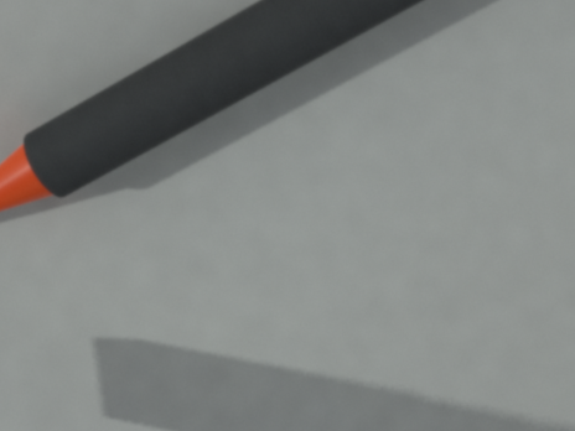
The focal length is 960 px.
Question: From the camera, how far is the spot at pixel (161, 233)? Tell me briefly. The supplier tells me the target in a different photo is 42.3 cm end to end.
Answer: 12.5 cm, roughly.

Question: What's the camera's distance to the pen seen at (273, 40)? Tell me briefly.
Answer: The depth is 10.4 cm.

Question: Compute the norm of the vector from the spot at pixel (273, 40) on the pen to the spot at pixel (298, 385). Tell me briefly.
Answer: Looks like 5.5 cm.

